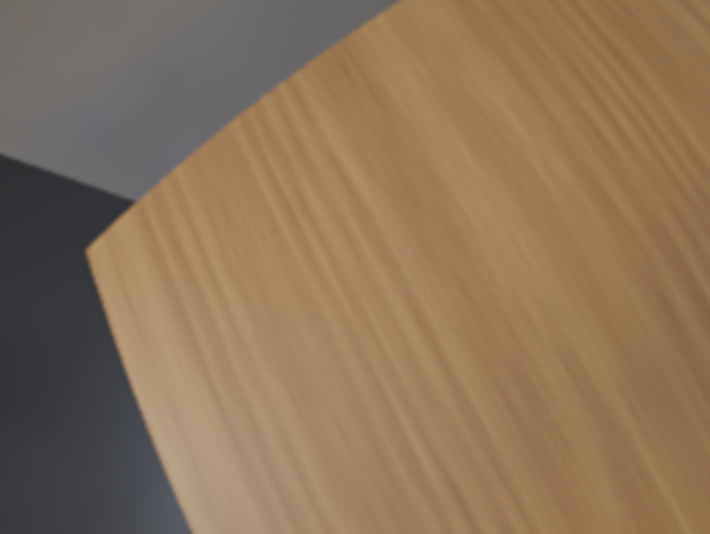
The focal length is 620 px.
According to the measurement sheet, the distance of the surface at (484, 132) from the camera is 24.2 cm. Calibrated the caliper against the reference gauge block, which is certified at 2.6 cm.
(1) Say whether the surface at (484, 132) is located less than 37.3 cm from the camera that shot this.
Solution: Yes
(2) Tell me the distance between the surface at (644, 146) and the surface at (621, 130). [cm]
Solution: 1.1 cm
